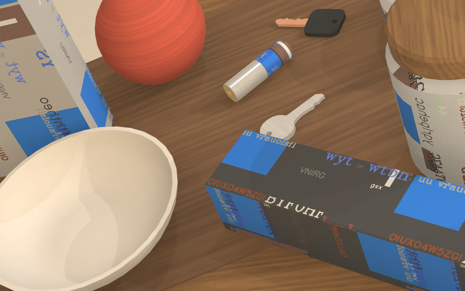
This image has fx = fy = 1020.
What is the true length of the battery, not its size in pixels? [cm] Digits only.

5.2

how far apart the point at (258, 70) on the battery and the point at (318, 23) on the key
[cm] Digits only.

6.1

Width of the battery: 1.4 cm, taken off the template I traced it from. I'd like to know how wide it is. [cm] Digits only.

1.4

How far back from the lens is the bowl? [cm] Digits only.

62.3

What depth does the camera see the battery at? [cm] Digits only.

65.1

